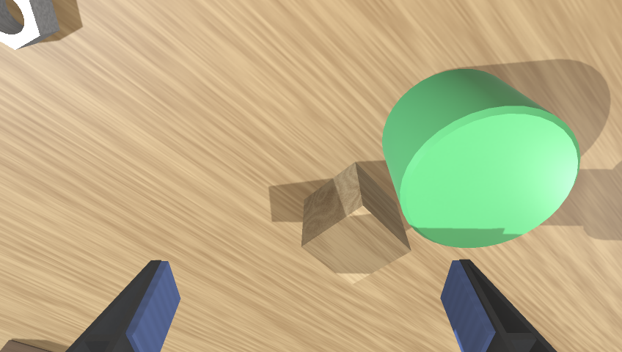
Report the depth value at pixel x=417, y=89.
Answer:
98 mm
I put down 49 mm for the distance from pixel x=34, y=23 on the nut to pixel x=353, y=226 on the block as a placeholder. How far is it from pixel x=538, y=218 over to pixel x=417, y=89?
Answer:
48 mm
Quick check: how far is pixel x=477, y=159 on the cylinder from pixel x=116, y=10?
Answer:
104 mm
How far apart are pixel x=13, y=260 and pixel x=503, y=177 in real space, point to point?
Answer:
198 mm
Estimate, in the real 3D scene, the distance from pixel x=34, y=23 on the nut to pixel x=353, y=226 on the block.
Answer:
102 mm
